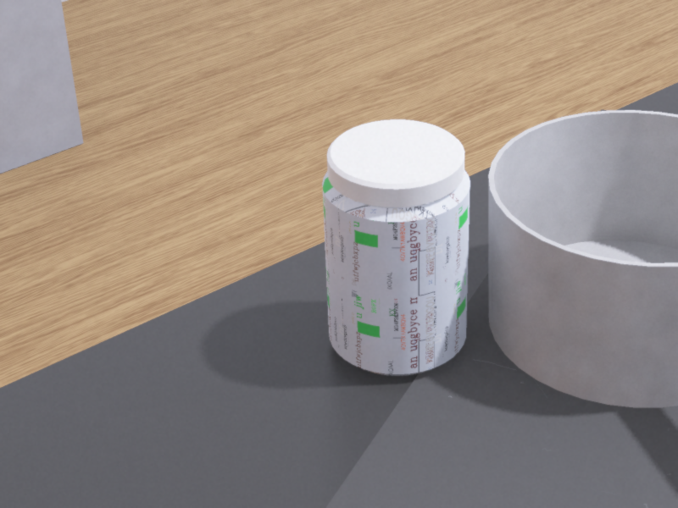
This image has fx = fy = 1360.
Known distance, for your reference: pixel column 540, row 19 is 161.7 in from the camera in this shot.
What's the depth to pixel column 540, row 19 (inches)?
161.7 in.
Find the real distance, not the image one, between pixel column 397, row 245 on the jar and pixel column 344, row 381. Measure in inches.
5.2 in.
